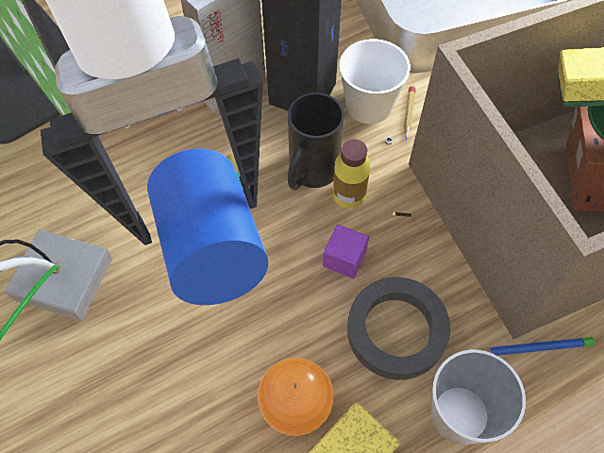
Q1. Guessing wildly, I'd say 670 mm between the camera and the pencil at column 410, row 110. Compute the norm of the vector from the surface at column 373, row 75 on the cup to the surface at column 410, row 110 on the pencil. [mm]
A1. 71 mm

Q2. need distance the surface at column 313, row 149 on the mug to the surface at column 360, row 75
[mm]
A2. 185 mm

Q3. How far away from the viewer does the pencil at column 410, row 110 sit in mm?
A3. 912 mm

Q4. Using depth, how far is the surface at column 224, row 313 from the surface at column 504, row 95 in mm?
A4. 423 mm

